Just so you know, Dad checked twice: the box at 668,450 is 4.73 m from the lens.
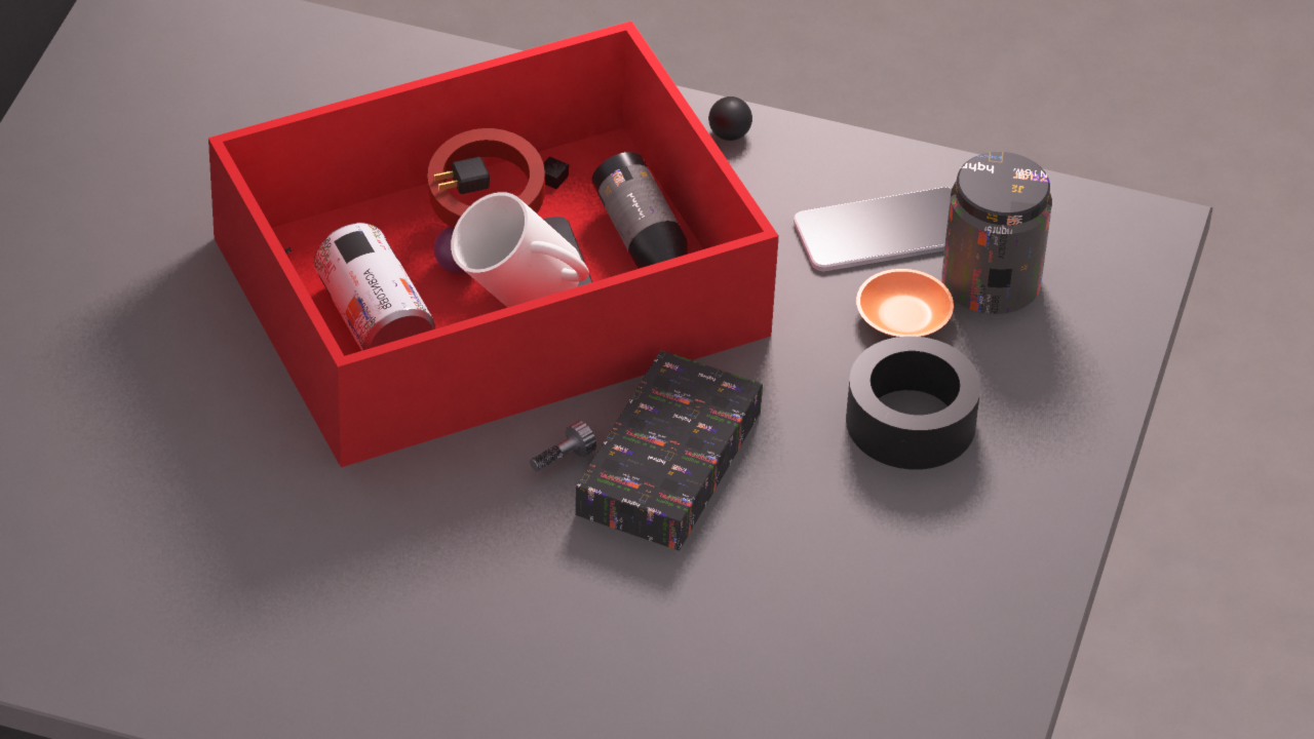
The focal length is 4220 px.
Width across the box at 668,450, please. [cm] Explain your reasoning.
Distance ~ 473.0 cm (from the question)
Opposite edges: (618, 420), (719, 479)
Size in the image = sqrt((719 - 618)**2 + (479 - 420)**2) = 117 px
Actual size = distance * size in the image / focal length = 473.0 * 117 / 4220 = 13.1 cm
